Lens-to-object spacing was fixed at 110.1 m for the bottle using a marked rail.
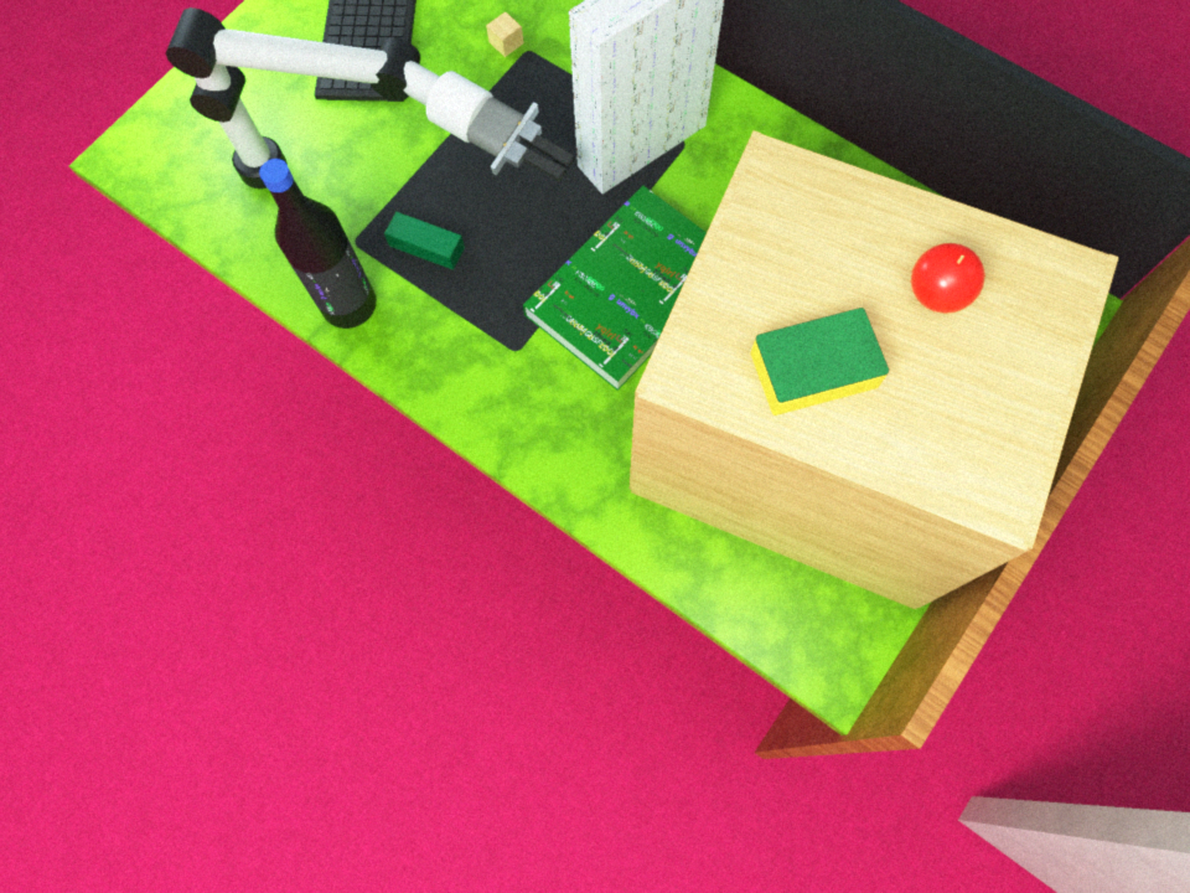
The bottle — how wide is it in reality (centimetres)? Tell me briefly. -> 7.2 cm wide.
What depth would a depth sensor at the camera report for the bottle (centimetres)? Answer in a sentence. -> It looks closer to 110.1 cm, so I'd double-check that 110.1 m.
